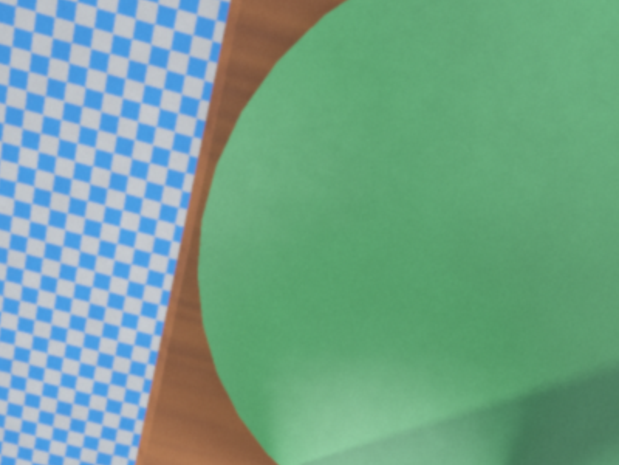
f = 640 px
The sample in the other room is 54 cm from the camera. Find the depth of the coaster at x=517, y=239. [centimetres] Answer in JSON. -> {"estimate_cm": 10.2}
